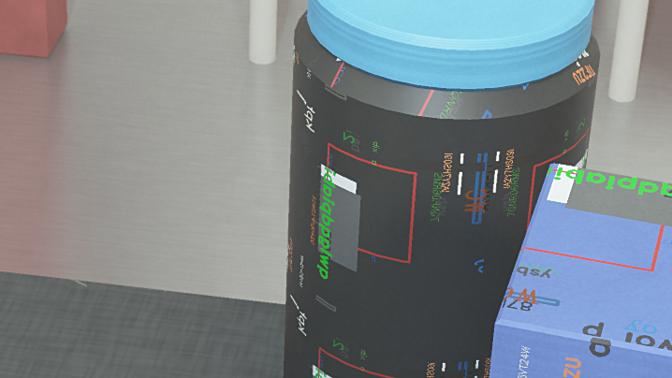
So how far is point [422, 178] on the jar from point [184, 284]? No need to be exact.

122 cm

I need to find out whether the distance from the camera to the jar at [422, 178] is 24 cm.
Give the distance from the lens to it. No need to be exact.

50 cm

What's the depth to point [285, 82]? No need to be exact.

203 cm

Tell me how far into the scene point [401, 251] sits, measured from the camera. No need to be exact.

52 cm

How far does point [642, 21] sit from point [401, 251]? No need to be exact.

150 cm

